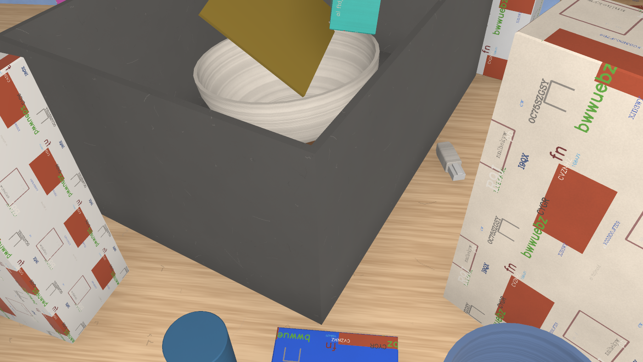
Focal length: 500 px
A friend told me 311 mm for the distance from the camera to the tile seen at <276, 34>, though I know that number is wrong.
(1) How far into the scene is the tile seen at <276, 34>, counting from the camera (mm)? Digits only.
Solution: 424
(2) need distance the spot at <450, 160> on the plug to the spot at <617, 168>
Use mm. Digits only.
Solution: 250
